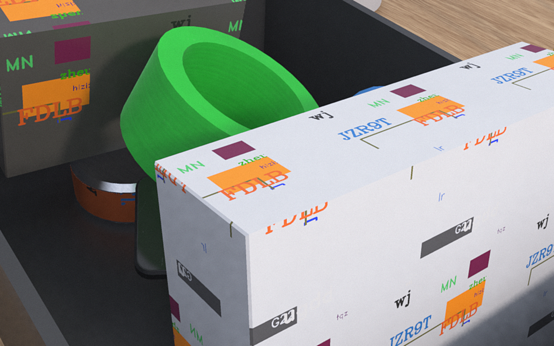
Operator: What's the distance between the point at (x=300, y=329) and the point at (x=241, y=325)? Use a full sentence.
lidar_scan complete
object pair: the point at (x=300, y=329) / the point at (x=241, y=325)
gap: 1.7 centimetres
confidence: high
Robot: The segment joining the point at (x=300, y=329) and the point at (x=241, y=325) has a length of 1.7 centimetres.
